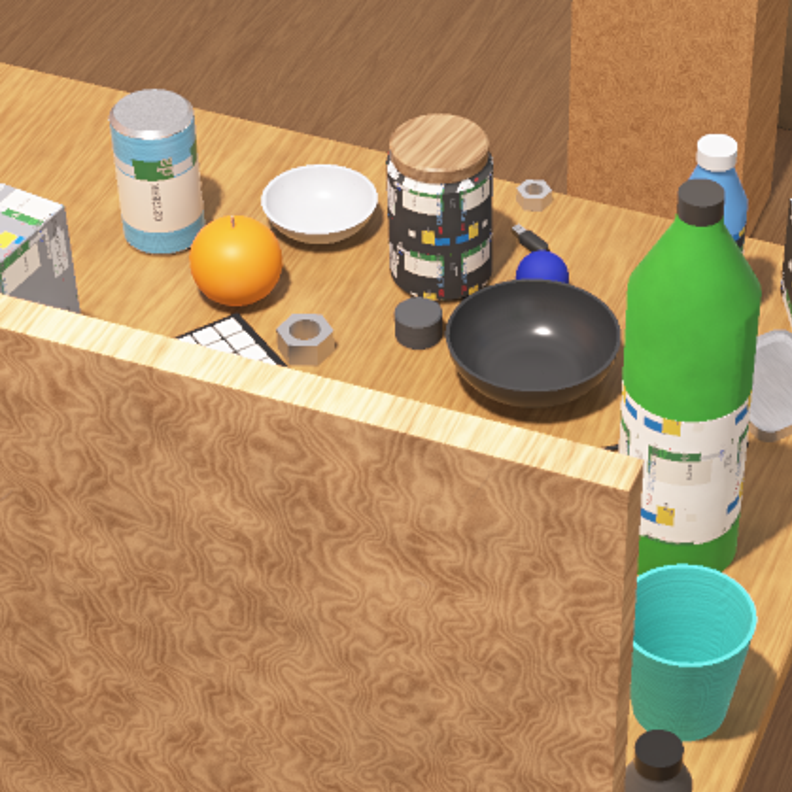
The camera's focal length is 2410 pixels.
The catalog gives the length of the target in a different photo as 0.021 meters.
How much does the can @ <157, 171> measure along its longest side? About 0.13 meters.
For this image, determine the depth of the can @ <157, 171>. About 1.9 meters.
